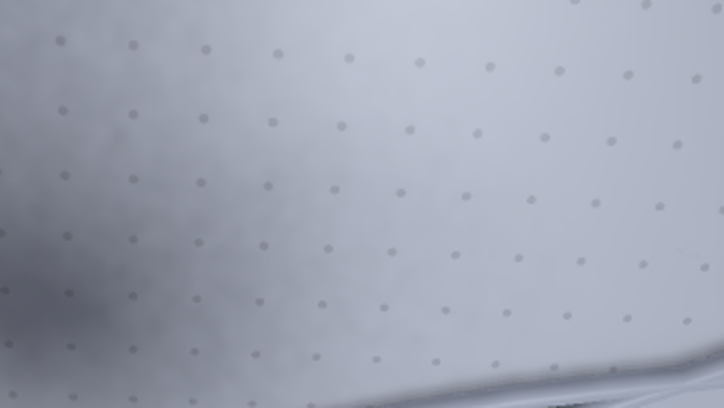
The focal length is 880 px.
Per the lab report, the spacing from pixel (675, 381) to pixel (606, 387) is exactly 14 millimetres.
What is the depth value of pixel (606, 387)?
185 millimetres

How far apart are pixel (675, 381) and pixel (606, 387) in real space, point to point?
14 millimetres

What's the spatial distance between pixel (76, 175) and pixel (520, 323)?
93 millimetres

